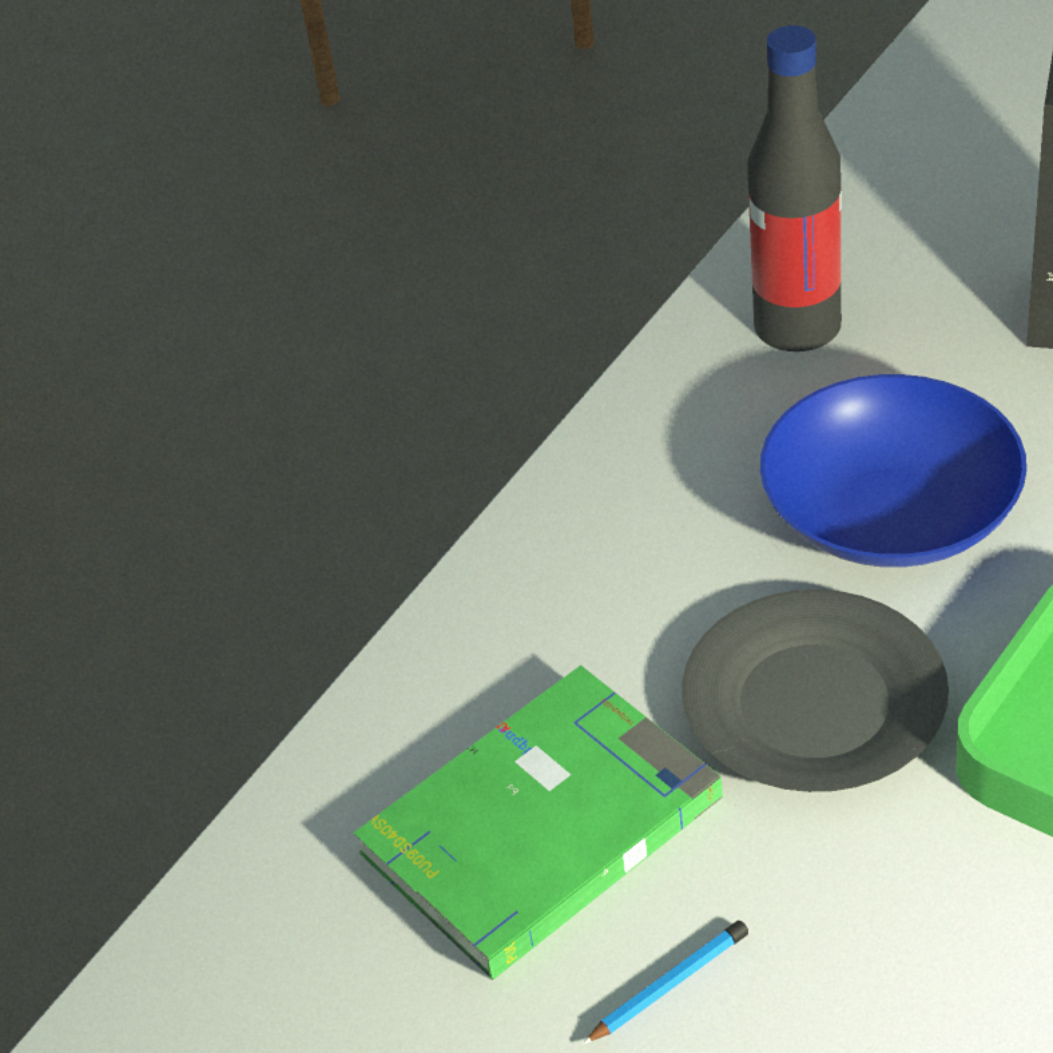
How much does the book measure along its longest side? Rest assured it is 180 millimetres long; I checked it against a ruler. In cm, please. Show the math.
Actual span ≈ 18.0 cm (as stated)
There's nothing to calculate: the length is 18.0 cm.
